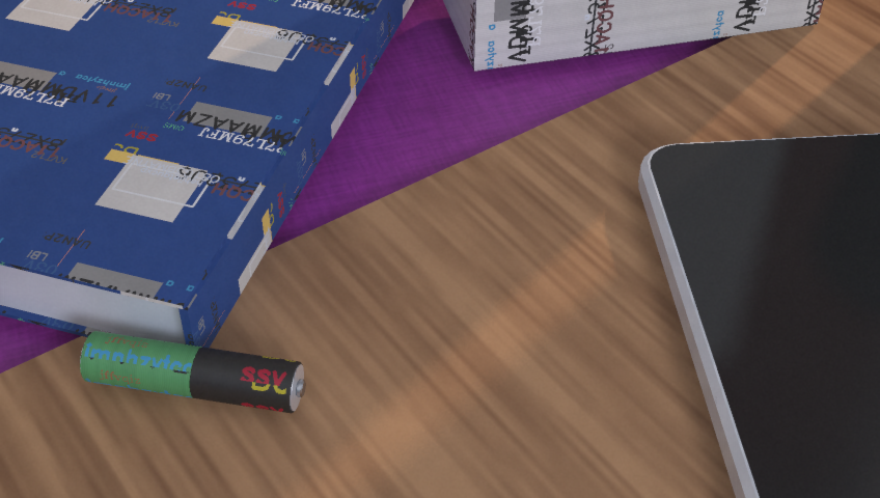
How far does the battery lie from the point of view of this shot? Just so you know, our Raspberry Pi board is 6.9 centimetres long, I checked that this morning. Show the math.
True span: about 4.6 cm
Opposite edges: (81, 354), (304, 388)
Span in pixels = sqrt((304 - 81)^2 + (388 - 354)^2) = 226 px
Focal length: about 1210 px
Depth = focal length * true span / span in pixels = 1210 * 4.6 / 226 = 24.6 cm
